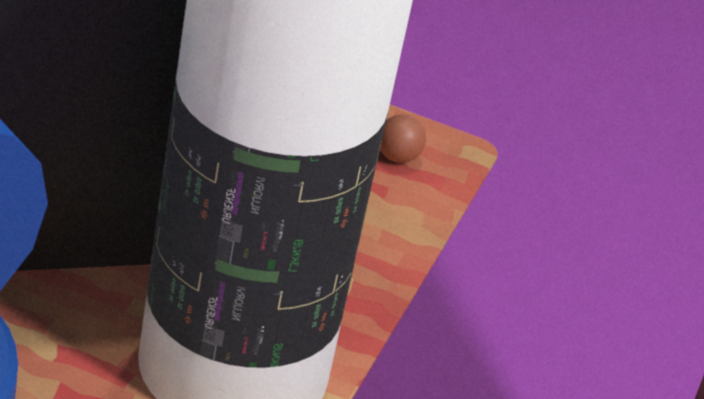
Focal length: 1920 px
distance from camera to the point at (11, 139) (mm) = 704
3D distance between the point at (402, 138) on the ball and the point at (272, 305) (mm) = 228
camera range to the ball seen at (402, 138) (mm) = 1010
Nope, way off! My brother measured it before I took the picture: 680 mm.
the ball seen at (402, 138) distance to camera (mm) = 680
